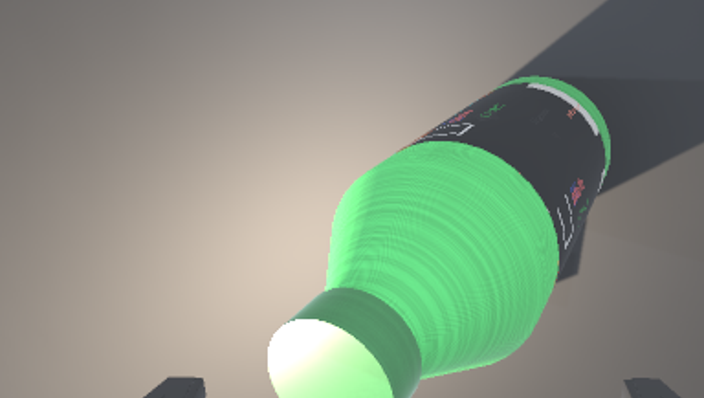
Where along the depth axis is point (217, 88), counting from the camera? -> ~34 centimeters
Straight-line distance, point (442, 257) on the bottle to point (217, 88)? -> ~23.6 centimeters
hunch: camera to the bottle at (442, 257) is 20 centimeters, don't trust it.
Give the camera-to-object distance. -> ~13.6 centimeters
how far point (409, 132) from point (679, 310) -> ~14.5 centimeters
